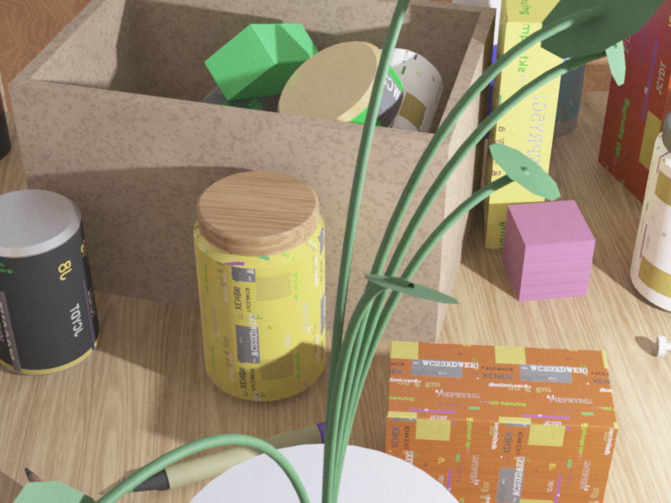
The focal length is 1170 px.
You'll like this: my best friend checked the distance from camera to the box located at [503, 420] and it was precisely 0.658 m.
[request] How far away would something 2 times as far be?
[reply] Going by the figure you gave, it's 1.316 m.
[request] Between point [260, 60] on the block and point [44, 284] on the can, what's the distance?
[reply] It comes to 0.222 m.
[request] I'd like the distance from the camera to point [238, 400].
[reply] The depth is 0.784 m.
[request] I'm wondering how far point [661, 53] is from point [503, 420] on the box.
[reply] 0.377 m
